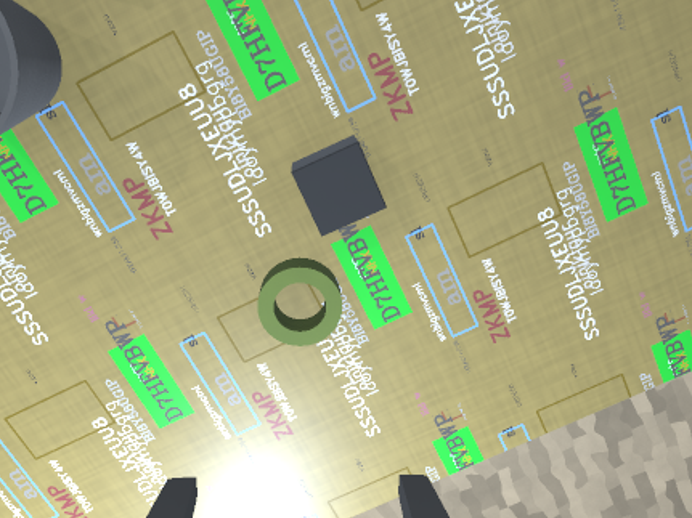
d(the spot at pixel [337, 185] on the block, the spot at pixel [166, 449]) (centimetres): 23
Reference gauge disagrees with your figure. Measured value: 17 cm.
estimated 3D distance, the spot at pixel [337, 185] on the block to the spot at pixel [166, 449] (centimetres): 17
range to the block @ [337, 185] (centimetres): 24
